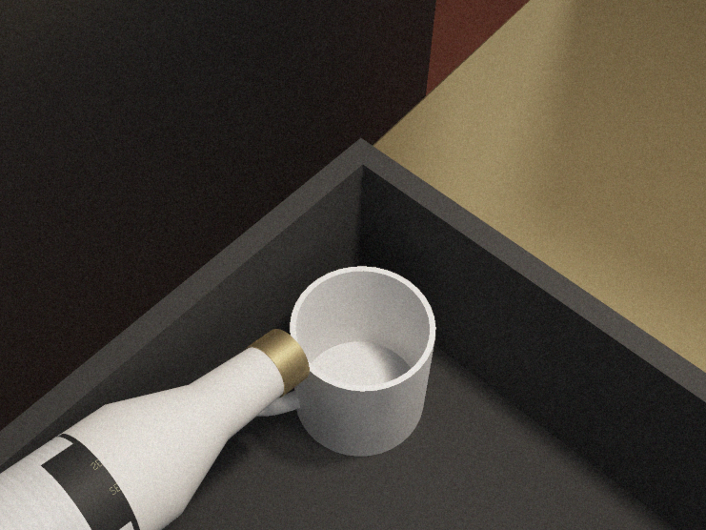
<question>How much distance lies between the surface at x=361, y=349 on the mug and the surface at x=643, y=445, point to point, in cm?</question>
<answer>17.2 centimetres</answer>
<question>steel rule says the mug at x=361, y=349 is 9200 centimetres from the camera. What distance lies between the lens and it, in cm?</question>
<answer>Roughly 57.2 centimetres. The 9200 centimetres figure must have the wrong number or unit.</answer>
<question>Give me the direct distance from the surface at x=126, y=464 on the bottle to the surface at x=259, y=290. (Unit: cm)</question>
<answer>13.6 centimetres</answer>
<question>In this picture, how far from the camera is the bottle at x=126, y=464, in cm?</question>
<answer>39.2 centimetres</answer>
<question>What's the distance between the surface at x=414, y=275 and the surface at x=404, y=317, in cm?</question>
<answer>2.6 centimetres</answer>
